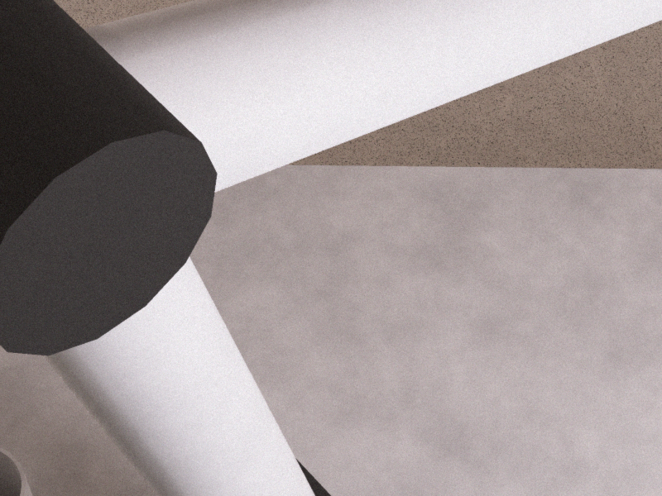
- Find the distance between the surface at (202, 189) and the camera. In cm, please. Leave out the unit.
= 56.1
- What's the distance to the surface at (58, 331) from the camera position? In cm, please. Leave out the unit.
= 55.7
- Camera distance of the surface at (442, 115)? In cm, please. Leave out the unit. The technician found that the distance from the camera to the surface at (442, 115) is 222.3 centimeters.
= 222.3
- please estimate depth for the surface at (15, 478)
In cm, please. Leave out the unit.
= 114.7
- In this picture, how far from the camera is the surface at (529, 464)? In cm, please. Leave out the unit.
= 121.2
